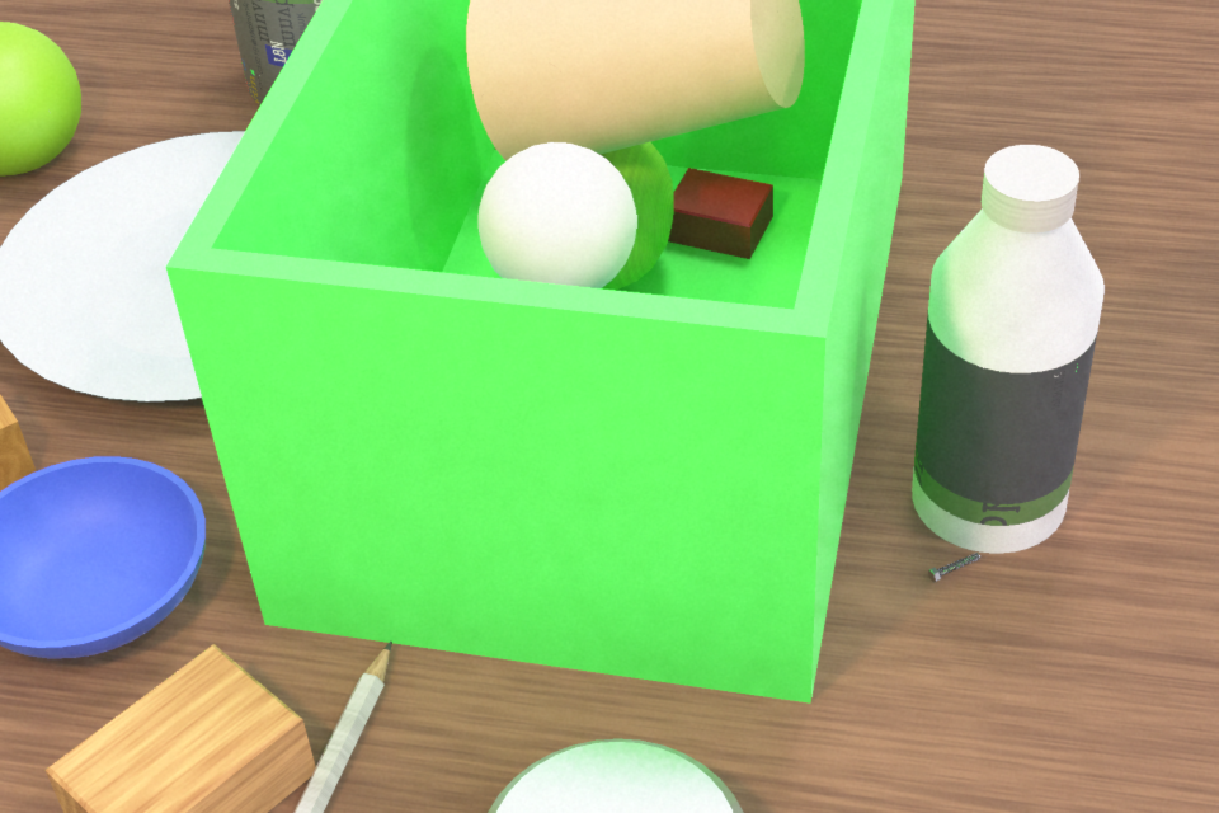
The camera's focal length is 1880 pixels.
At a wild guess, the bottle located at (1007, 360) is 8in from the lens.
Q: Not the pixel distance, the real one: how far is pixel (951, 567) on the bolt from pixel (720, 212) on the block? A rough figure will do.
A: ~8in
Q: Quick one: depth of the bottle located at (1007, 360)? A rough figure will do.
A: ~25in
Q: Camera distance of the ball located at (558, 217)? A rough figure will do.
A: ~25in
